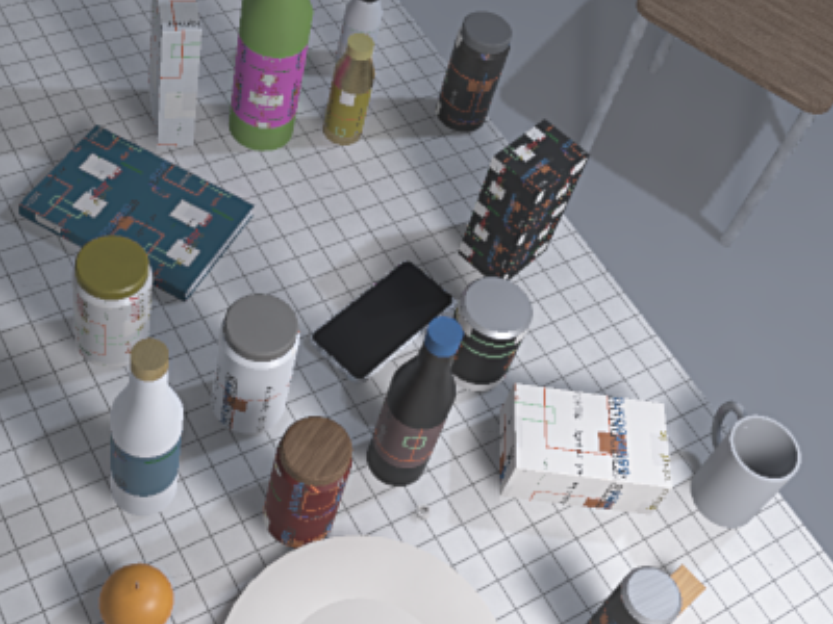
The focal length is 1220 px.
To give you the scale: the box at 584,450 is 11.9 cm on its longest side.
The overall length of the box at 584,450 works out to 11.9 cm.
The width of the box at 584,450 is 7.8 cm.
